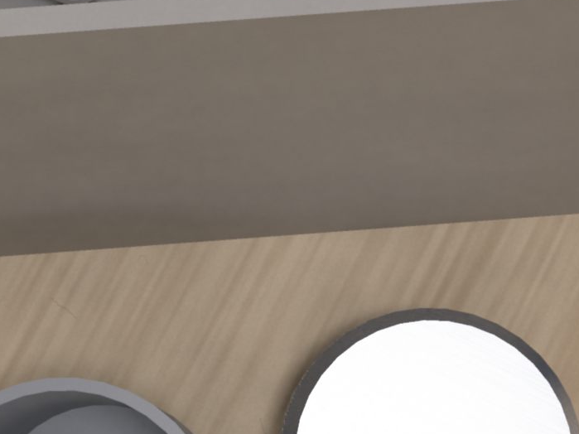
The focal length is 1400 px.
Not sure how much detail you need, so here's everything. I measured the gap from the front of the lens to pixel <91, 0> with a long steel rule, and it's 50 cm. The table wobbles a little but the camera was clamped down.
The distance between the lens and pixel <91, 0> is 50 cm.
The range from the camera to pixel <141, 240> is 48.3 cm.
